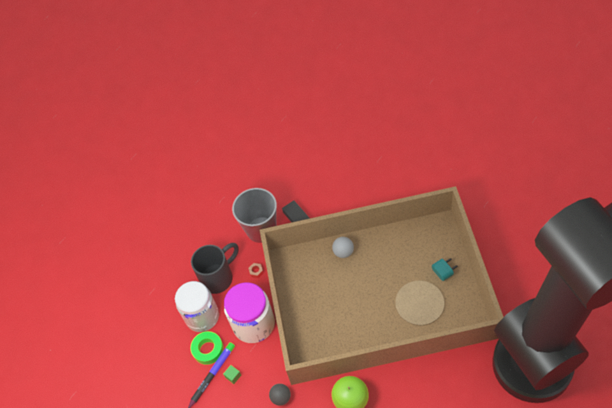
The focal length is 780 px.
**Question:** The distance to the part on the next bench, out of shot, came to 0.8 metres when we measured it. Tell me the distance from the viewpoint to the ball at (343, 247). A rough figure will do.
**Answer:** 1.5 metres.

